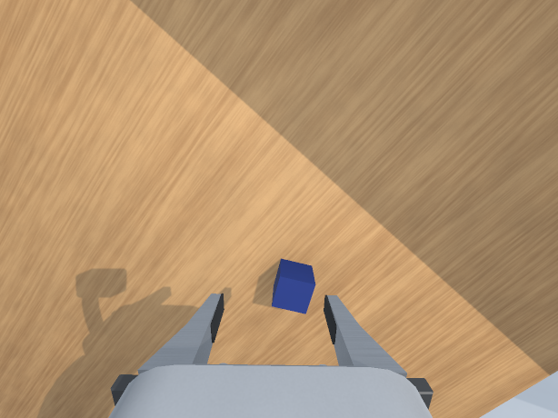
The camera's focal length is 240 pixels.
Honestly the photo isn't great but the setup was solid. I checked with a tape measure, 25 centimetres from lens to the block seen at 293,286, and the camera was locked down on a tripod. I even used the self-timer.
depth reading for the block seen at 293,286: 25 centimetres
